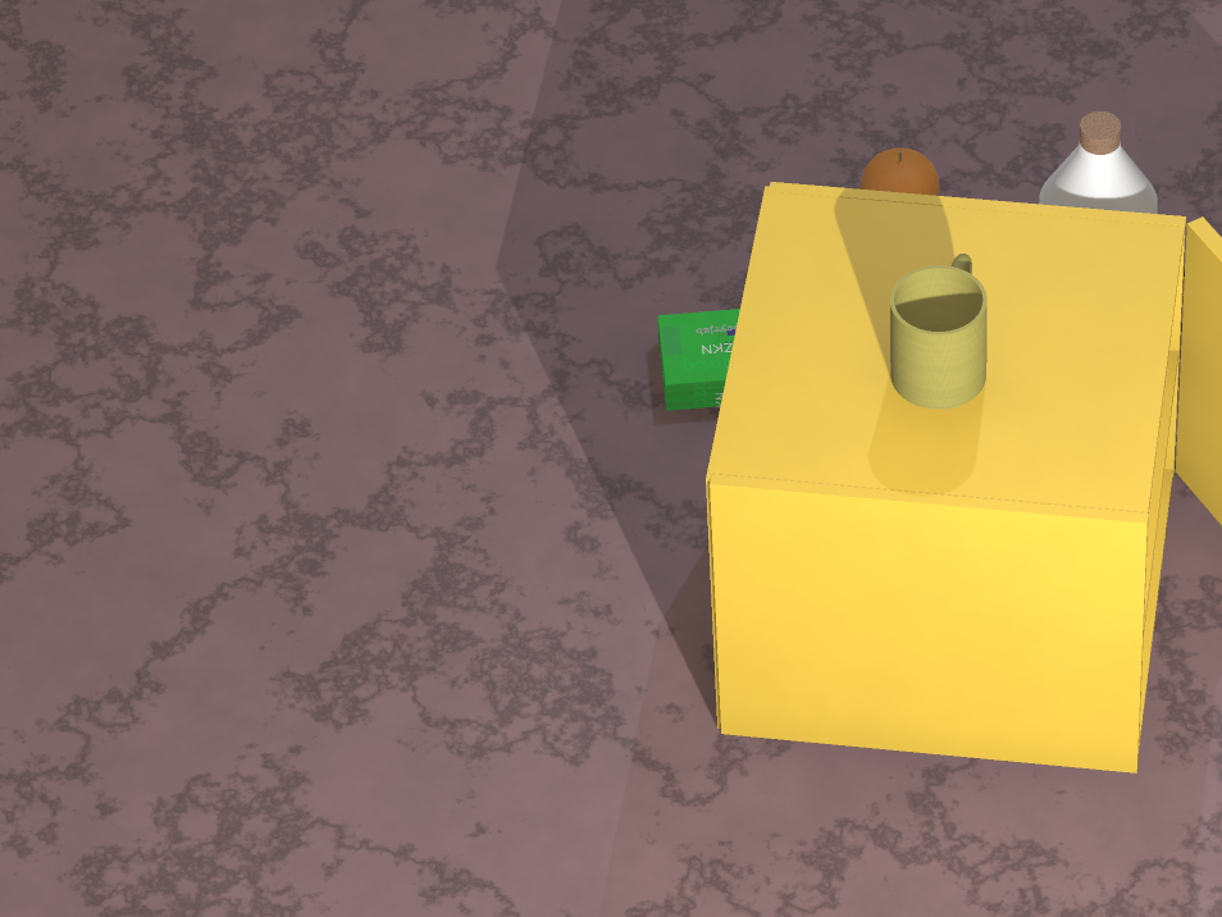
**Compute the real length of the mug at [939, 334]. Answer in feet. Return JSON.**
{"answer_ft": 0.3}

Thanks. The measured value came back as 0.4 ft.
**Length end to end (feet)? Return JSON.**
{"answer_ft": 0.4}

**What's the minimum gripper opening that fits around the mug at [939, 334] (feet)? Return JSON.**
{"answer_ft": 0.3}

